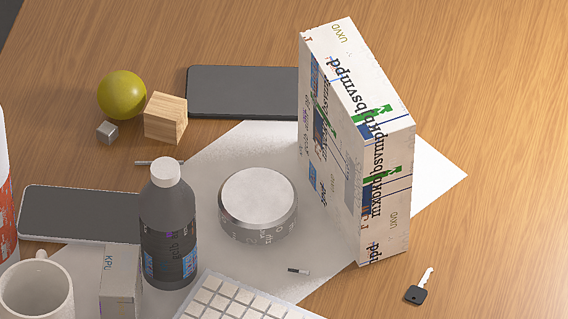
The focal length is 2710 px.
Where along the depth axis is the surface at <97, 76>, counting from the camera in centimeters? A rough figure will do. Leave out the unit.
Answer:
302
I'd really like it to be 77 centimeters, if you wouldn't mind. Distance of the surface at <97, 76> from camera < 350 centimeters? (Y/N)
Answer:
Y
